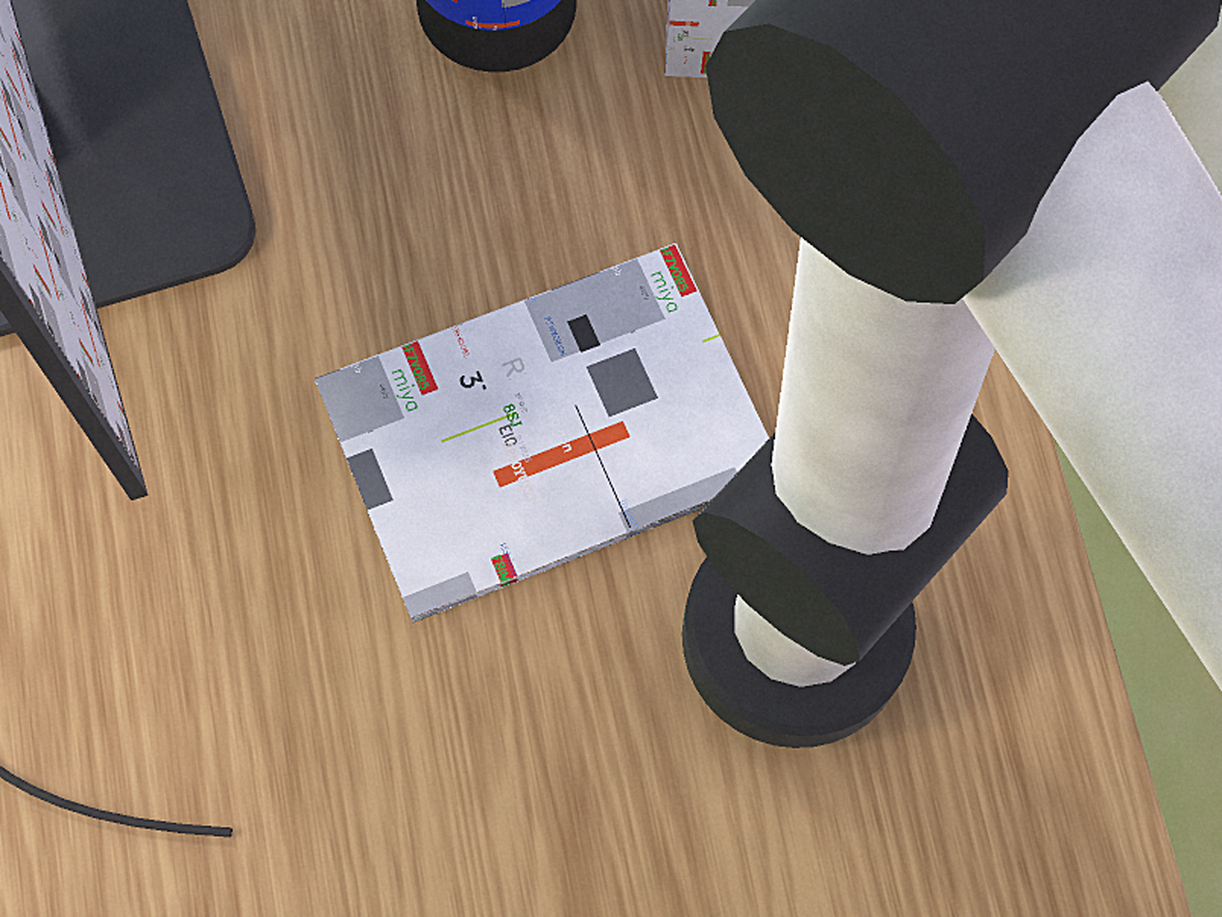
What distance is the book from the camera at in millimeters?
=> Roughly 939 mm.
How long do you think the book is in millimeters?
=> 200 mm, roughly.
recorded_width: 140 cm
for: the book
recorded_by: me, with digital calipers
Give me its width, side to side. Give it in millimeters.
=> That 140 cm doesn't fit this picture. I'd estimate 138 mm.
